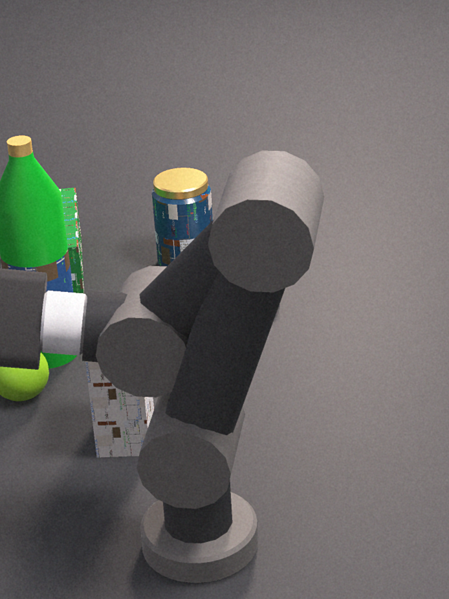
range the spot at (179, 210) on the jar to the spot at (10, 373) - 0.4m
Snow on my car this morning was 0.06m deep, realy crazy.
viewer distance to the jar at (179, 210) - 2m
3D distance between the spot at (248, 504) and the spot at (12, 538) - 0.3m
